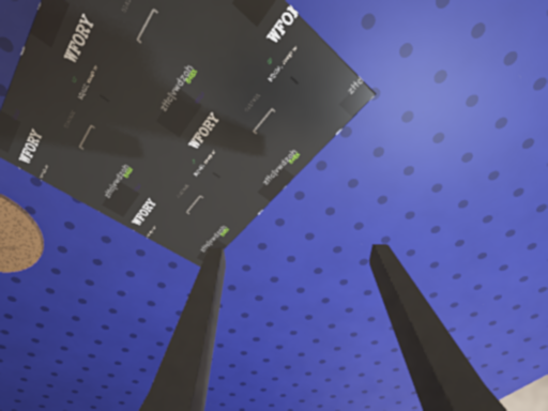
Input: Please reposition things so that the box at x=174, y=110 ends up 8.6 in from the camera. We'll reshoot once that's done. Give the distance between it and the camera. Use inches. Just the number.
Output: 6.4
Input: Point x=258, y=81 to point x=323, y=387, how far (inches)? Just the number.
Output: 18.1
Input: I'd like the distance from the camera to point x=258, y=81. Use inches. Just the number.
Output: 6.1
